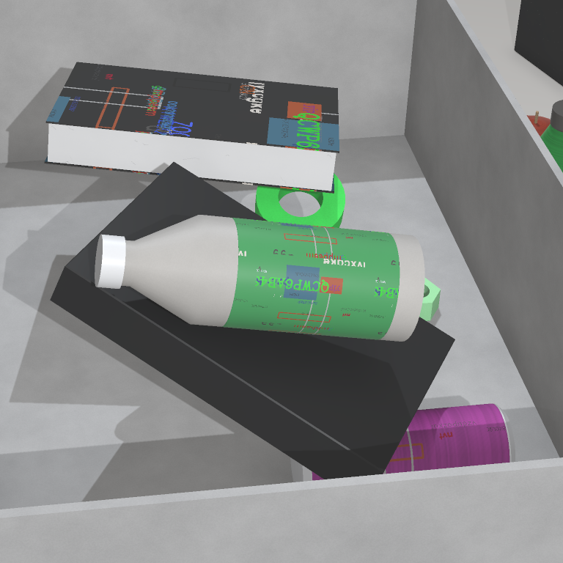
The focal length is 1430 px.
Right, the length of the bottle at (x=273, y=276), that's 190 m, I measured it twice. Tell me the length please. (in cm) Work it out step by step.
190 m can't be right, so I'll go by the picture.
Distance from the camera ≈ 80.9 cm
Edges: (95, 260), (424, 289)
Size in the image = √((424 - 95)² + (289 - 260)²) = 330 px
True size = distance from the camera · size in the image / focal length = 80.9 · 330 / 1430 = 18.7 cm
